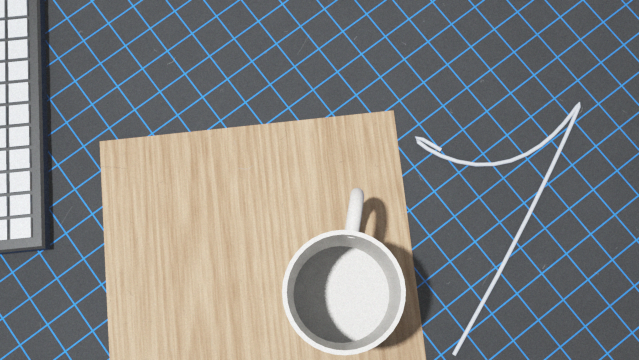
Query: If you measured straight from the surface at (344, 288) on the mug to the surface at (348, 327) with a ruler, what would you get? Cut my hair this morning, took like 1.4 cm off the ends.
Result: roughly 3 cm
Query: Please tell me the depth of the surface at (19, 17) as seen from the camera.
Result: roughly 57.3 cm
